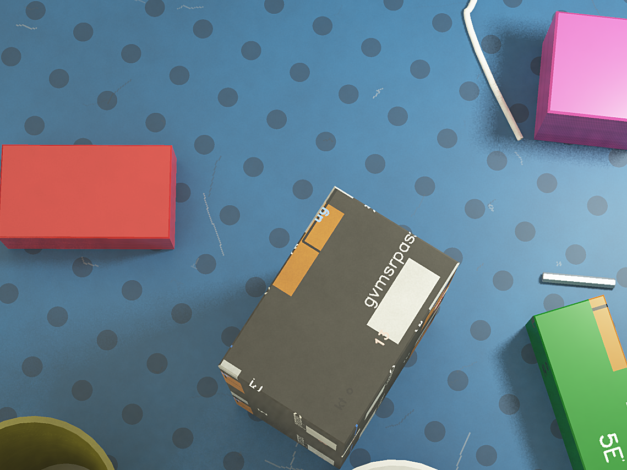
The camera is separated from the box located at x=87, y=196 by 34.2 inches.
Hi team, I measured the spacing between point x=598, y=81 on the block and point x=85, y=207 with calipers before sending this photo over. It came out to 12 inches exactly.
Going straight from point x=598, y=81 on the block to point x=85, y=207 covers 12 inches.
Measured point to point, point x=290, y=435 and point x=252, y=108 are 8 inches apart.
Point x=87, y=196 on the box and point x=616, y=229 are 12.4 inches apart.
